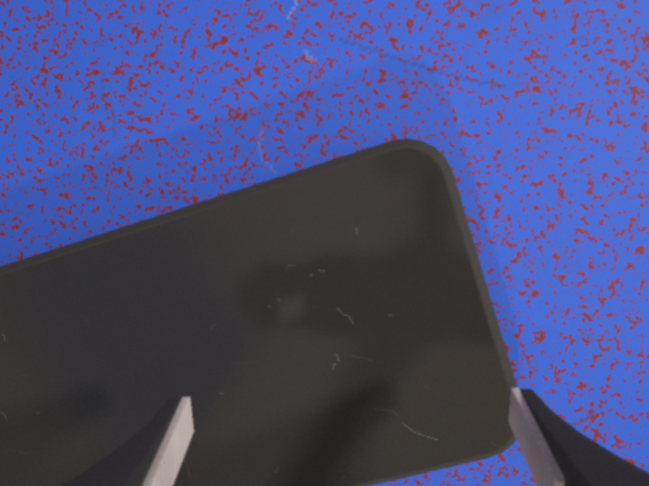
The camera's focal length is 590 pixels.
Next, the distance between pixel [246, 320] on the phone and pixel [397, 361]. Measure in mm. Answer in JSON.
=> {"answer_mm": 33}
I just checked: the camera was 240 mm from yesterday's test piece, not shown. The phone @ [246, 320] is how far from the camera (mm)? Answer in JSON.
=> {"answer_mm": 127}
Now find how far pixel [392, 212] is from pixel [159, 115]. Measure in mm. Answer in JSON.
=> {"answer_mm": 56}
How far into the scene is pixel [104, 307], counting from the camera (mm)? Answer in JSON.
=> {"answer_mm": 131}
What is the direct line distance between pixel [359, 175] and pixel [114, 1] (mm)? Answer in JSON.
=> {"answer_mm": 66}
